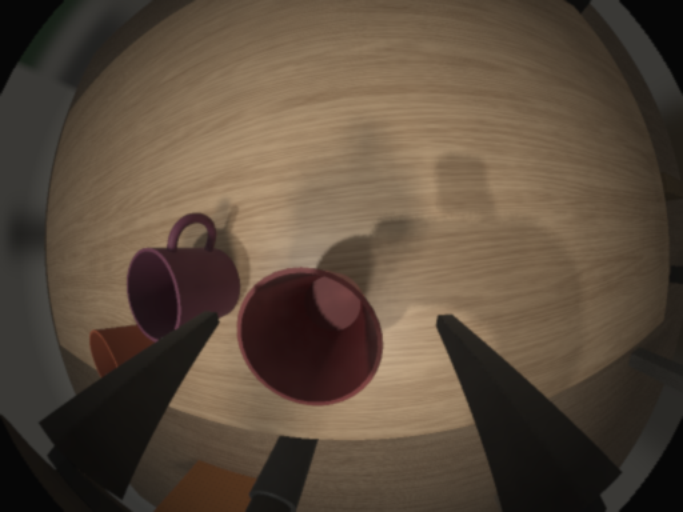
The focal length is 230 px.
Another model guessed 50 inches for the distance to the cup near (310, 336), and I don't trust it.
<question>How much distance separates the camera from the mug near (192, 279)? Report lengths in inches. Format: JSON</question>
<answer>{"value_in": 6.5}</answer>
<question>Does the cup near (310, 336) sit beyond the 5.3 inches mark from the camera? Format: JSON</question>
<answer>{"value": true}</answer>
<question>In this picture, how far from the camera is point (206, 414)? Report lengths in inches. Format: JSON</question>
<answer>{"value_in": 10.1}</answer>
